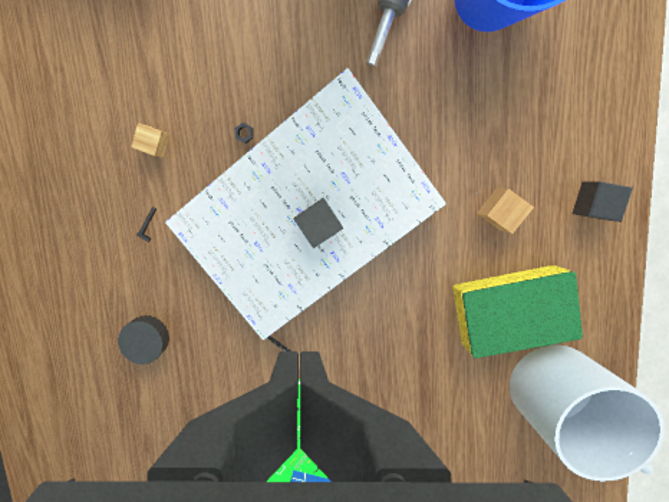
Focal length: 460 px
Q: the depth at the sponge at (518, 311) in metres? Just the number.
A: 0.43
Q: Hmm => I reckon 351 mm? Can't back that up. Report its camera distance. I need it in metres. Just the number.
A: 0.43
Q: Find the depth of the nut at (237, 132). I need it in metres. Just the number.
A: 0.432
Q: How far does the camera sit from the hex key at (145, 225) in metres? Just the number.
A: 0.446
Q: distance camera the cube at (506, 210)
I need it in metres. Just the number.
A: 0.427
